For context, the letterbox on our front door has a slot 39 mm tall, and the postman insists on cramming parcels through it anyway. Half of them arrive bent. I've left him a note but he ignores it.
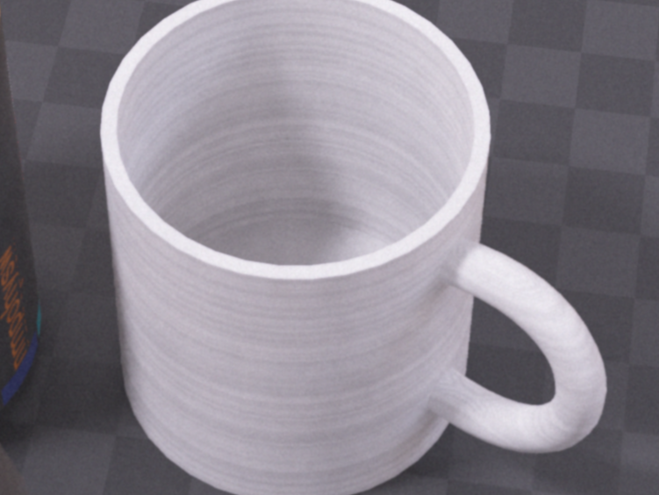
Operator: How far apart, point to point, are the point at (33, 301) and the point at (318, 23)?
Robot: 88 mm
